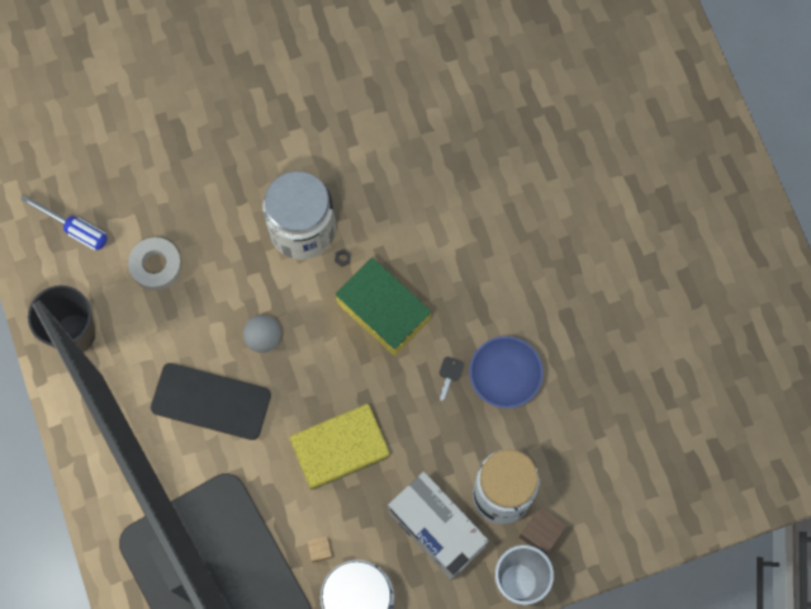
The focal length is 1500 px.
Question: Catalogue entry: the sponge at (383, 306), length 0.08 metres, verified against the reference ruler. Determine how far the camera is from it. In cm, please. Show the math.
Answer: Actual size = 8.0 cm (from the question)
Endpoints: (352, 277), (415, 335)
Size in the image = sqrt((415 - 352)^2 + (335 - 277)^2) = 86 px
Depth = focal length * actual size / size in the image = 1500 * 8.0 / 86 = 139.5 cm
